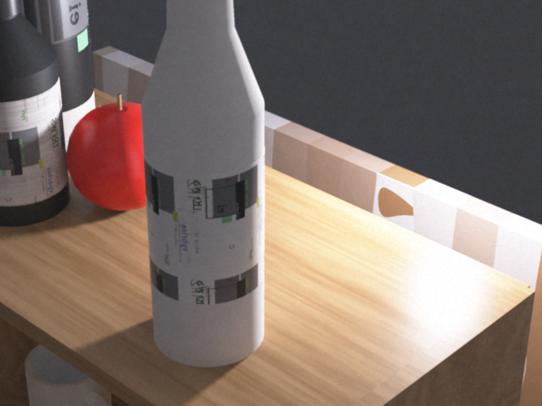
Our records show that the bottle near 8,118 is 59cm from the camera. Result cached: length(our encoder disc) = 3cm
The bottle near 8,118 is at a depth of 59cm.
